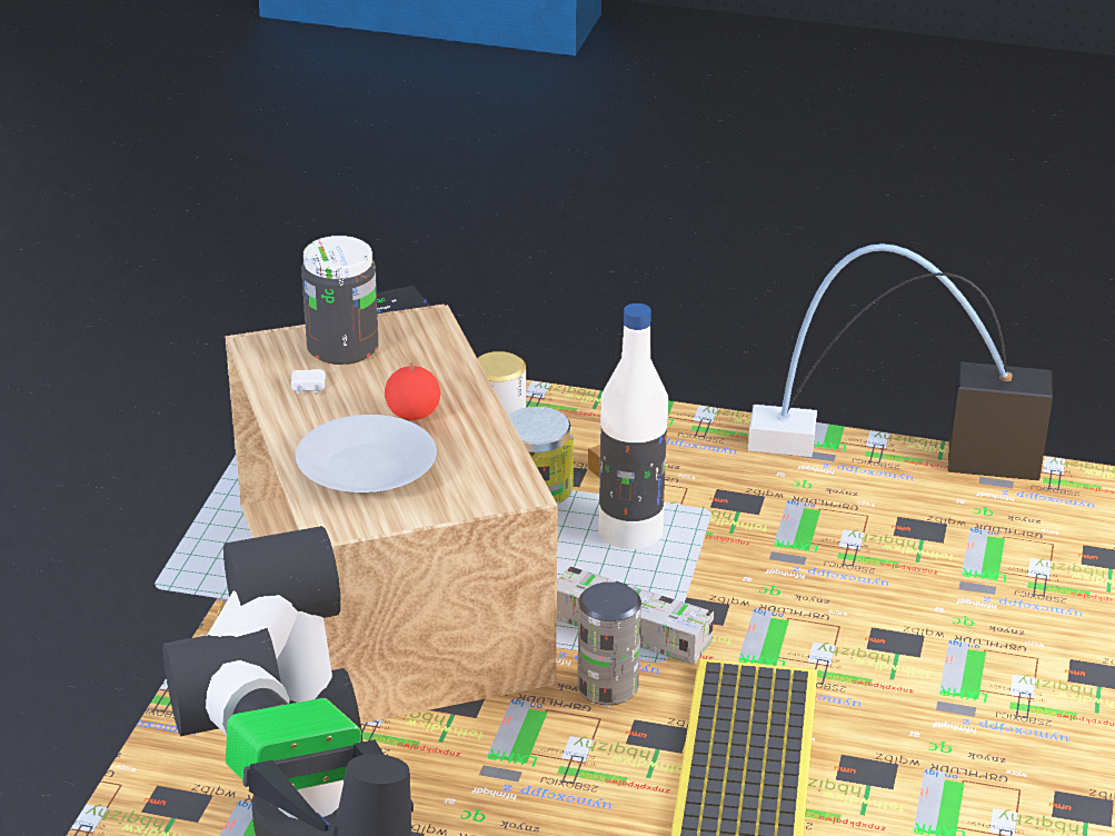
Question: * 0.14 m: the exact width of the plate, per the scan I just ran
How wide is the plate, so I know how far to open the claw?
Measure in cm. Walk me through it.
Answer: True span = 14.0 cm (given)
So the width is 14.0 cm.
